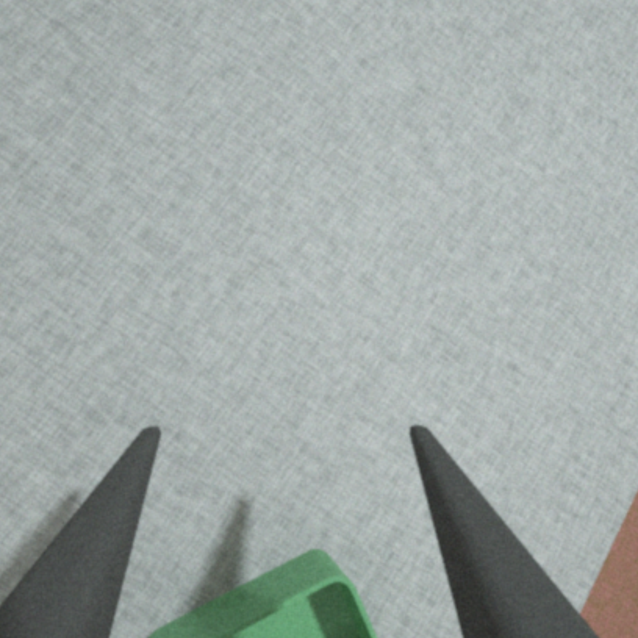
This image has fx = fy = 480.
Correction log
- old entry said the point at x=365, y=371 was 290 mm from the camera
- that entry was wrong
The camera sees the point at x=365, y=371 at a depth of 286 mm.
